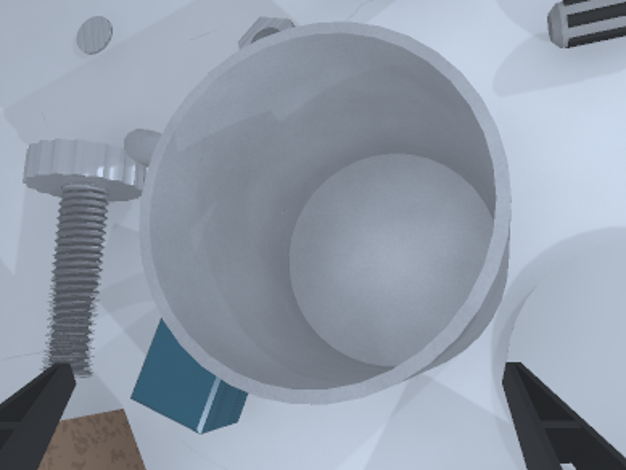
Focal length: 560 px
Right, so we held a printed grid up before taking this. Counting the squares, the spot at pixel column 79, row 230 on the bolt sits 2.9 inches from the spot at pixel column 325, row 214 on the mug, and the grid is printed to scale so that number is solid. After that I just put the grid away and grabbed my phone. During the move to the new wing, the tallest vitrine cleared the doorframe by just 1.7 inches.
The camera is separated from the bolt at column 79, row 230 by 6.7 inches.
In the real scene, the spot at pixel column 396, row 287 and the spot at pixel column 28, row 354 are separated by 5 inches, point to point.
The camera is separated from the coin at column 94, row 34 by 8.2 inches.
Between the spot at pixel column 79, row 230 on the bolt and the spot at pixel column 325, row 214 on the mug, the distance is 2.9 inches.
